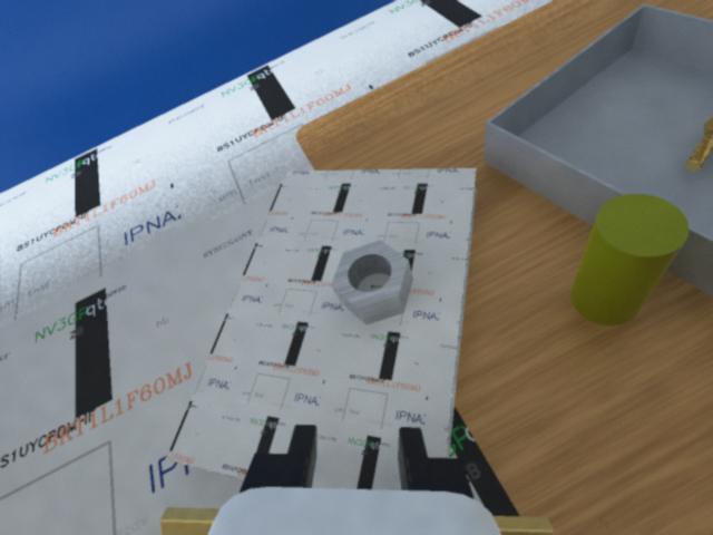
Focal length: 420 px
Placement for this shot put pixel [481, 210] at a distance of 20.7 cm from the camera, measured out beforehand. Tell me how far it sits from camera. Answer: 20.7 cm
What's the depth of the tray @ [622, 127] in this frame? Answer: 21.1 cm
